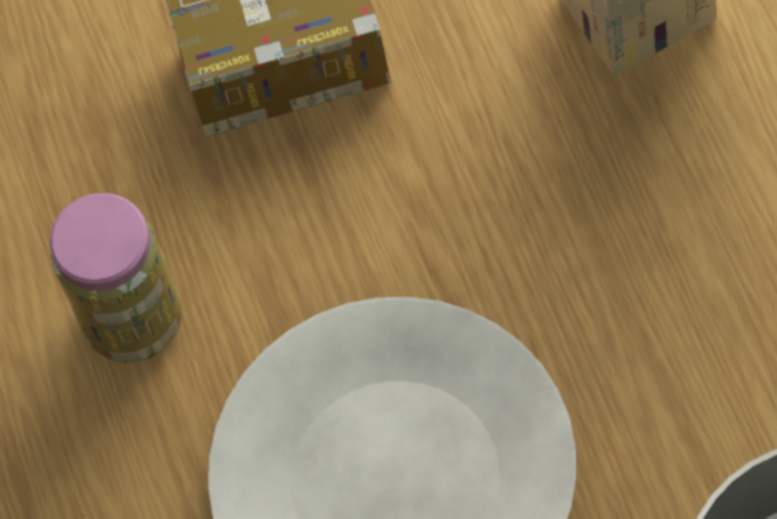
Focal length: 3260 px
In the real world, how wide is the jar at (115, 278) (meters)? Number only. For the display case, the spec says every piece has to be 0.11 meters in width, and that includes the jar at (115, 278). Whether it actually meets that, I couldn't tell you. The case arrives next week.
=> 0.06
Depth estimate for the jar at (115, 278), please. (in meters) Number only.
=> 1.92
